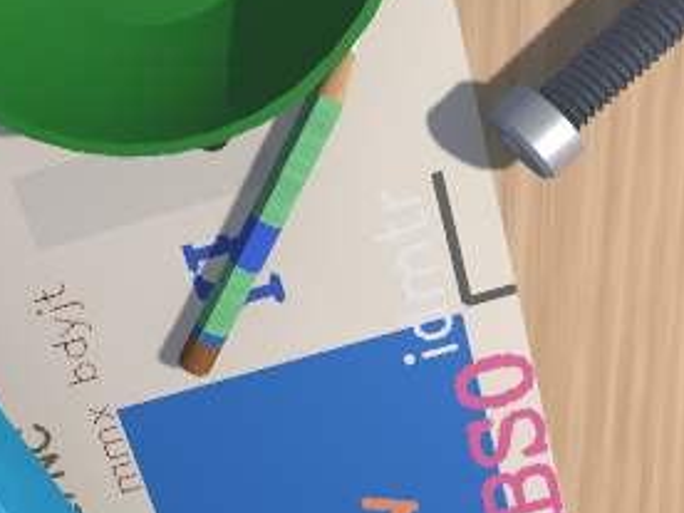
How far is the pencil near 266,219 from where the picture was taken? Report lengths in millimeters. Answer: 211 millimeters
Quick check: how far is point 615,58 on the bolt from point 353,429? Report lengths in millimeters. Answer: 131 millimeters
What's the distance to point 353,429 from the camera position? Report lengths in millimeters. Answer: 244 millimeters
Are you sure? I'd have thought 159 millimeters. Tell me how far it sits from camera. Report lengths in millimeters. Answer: 244 millimeters
